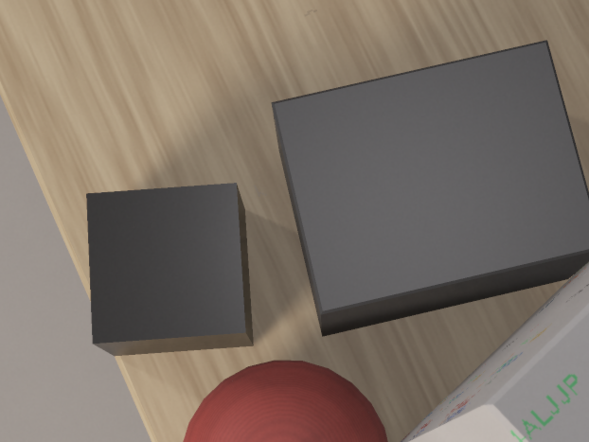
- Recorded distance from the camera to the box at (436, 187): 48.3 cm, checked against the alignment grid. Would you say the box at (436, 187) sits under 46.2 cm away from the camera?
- Nope
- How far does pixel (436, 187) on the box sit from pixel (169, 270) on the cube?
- 9.5 cm
